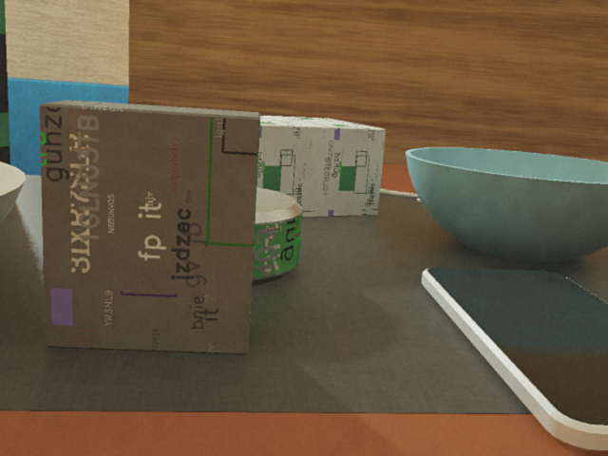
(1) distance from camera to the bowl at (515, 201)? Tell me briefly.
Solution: Measured from the camera, the bowl at (515, 201) is 33.9 centimetres away.
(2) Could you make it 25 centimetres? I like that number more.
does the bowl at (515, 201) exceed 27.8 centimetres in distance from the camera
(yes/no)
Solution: yes
